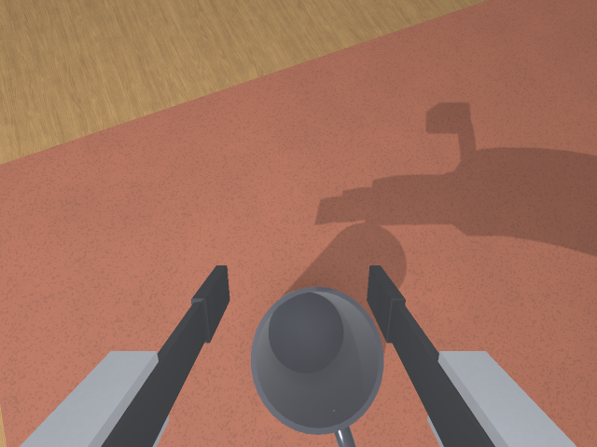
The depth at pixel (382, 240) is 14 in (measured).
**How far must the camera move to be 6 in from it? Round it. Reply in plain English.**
That comes to 8 in.

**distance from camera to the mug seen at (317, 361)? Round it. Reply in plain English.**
It's 12 in away.

